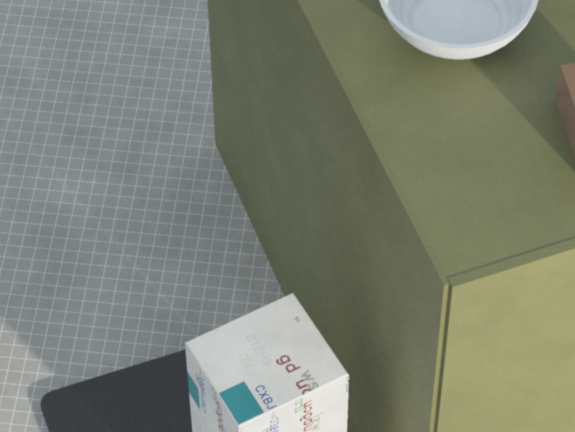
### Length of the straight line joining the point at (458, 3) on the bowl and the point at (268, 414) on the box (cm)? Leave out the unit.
26.6

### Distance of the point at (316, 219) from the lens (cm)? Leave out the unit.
130.9

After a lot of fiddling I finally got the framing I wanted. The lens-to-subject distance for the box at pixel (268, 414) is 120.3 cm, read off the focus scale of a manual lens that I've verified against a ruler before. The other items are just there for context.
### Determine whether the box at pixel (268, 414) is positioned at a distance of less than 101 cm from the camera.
No.

